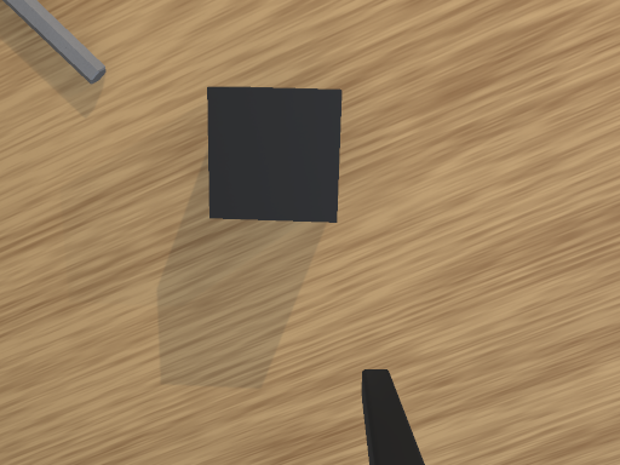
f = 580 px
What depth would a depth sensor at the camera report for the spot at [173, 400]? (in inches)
11.2 in
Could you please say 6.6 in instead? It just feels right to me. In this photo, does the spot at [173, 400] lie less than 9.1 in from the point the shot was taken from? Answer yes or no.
no
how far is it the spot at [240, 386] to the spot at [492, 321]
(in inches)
4.8 in
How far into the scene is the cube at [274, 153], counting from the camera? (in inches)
8.1 in
